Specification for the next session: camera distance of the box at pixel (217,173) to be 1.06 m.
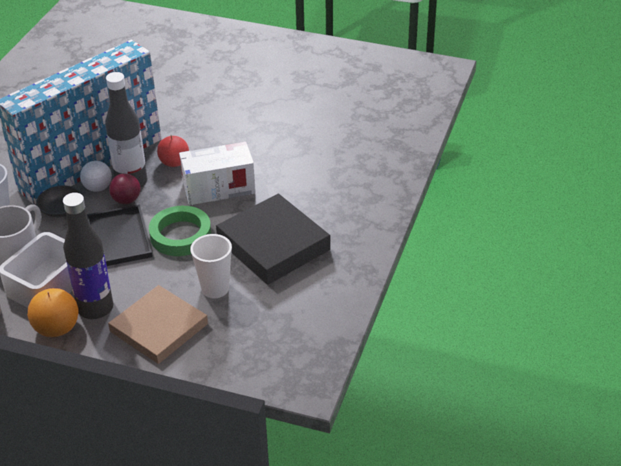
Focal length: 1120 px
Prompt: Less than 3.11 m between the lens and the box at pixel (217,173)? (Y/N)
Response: Y.

